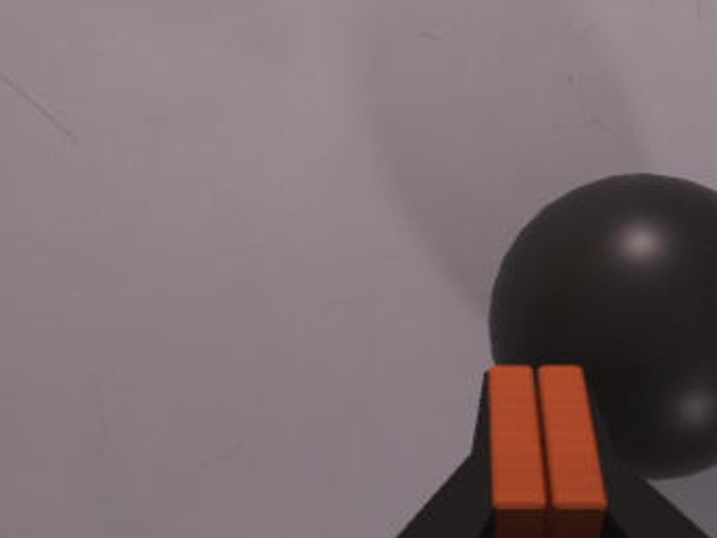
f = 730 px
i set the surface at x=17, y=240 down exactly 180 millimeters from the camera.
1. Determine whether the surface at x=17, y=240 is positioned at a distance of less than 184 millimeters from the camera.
yes
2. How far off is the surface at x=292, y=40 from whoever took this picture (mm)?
~180 millimeters
